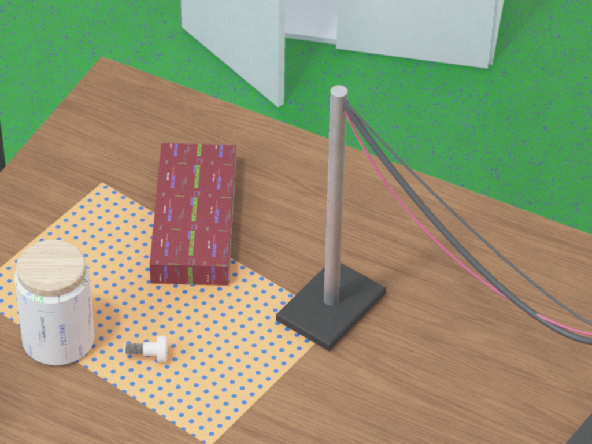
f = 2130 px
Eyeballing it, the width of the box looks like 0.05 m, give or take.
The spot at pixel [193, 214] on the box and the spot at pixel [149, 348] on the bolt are 0.21 m apart.
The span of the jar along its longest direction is 0.15 m.
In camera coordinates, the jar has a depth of 2.43 m.
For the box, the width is 0.1 m.
